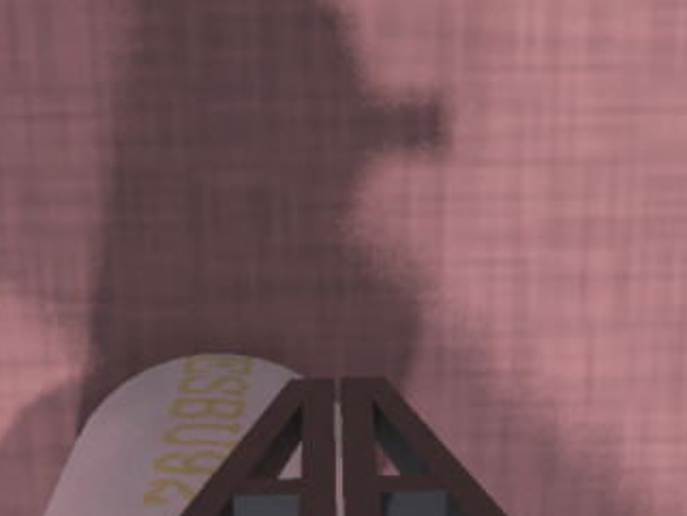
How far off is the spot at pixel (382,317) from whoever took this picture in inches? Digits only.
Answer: 11.3
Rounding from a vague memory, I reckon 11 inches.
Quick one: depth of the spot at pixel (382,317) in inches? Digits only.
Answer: 11.3
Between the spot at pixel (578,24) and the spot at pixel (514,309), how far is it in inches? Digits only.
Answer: 2.4
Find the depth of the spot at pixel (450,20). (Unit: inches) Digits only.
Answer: 10.6
